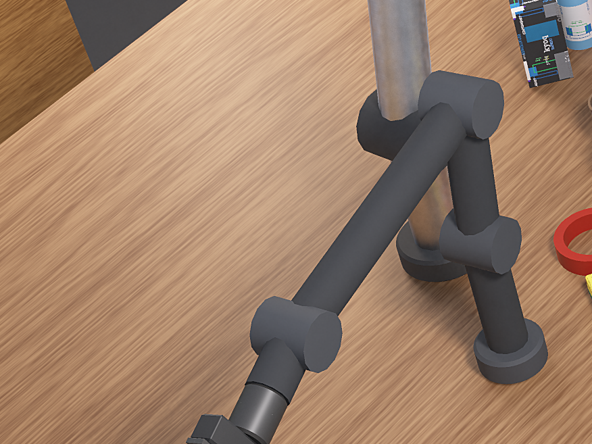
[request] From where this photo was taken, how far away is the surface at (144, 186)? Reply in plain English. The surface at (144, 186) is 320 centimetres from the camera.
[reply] The depth of the surface at (144, 186) is 320 centimetres.
